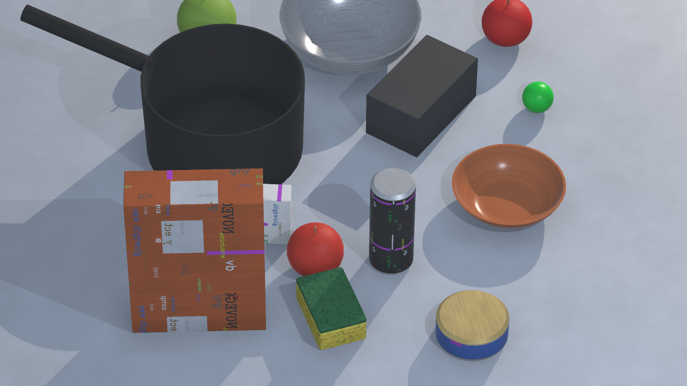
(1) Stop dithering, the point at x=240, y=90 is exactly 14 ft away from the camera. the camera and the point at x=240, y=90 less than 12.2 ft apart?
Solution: no
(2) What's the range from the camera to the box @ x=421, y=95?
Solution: about 13.6 ft
